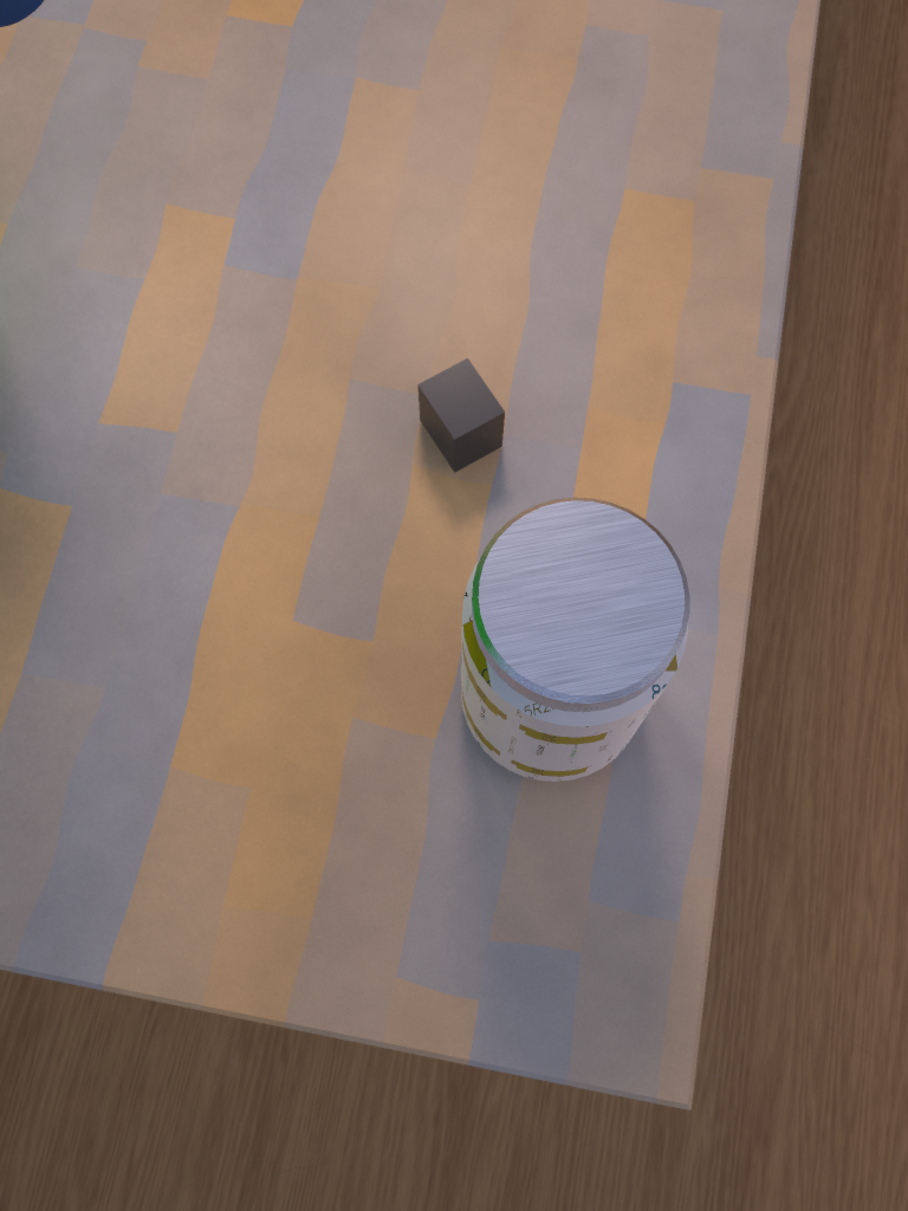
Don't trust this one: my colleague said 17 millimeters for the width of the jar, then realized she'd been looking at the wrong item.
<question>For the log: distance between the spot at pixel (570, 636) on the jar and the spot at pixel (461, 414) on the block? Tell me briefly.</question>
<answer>Close to 158 millimeters.</answer>
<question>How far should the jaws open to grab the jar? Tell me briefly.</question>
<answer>roughly 71 millimeters</answer>
